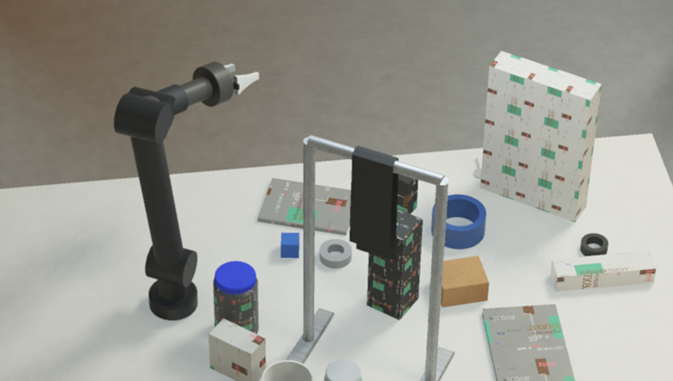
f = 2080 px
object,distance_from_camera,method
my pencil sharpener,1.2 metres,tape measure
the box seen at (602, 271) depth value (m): 3.8
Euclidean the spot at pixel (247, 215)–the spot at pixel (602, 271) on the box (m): 0.7
